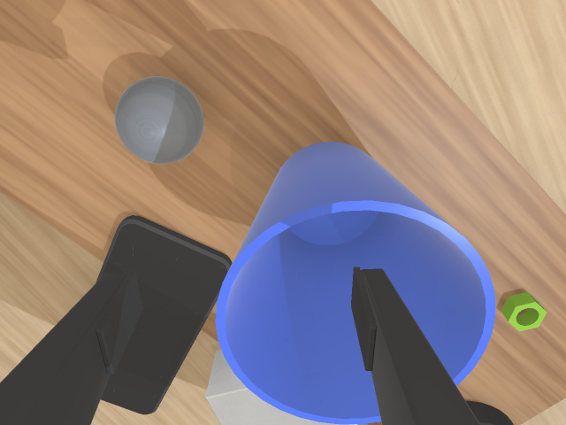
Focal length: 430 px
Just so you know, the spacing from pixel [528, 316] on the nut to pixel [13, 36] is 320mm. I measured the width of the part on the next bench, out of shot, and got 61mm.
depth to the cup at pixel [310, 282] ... 217mm
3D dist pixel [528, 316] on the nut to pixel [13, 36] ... 320mm
